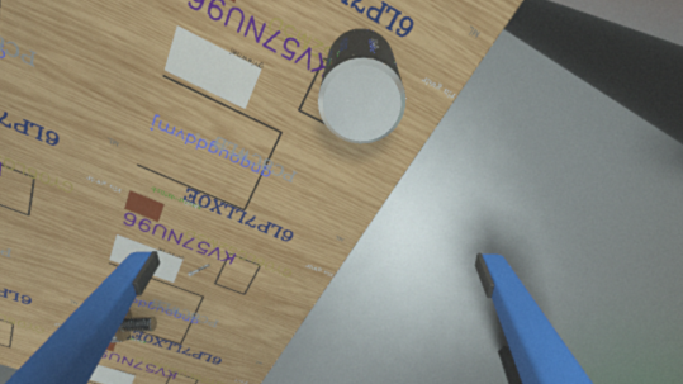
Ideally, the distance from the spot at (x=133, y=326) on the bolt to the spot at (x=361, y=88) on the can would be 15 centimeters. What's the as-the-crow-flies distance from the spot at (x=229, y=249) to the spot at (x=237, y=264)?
2.6 centimeters.

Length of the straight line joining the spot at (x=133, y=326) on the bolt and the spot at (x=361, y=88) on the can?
48 centimeters.

